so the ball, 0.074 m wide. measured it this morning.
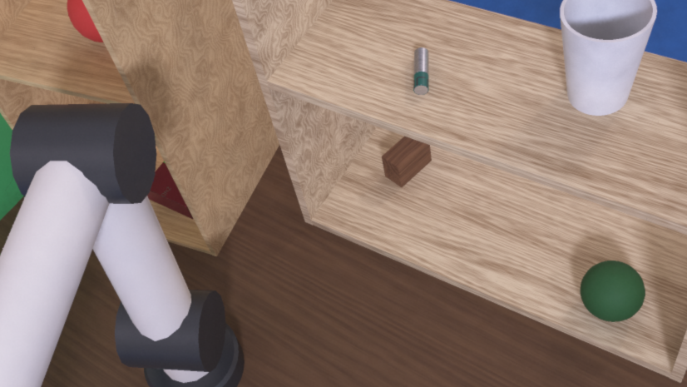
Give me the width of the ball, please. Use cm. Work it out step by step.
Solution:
True span = 7.4 cm, as given
Answer: 7.4 cm
